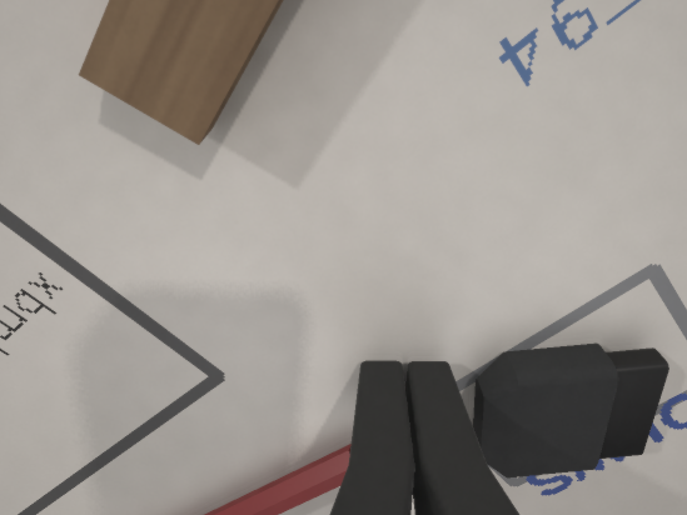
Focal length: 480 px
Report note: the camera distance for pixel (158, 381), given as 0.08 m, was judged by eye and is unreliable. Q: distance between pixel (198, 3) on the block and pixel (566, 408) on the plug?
0.096 m.
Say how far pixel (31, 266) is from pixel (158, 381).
0.033 m.
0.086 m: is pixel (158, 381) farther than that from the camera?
Yep.
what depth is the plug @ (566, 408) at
0.096 m.
